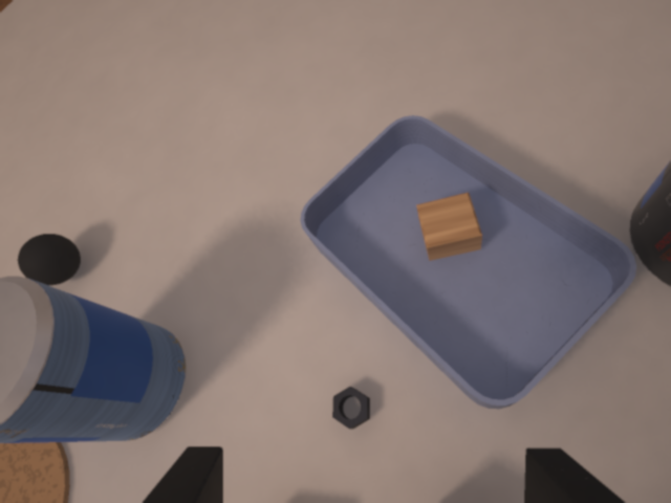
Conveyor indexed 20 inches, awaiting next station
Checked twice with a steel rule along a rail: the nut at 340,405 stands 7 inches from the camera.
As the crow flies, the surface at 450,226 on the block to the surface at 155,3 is 13 inches.
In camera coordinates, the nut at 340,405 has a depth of 7 inches.
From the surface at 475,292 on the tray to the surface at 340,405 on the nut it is 3 inches.
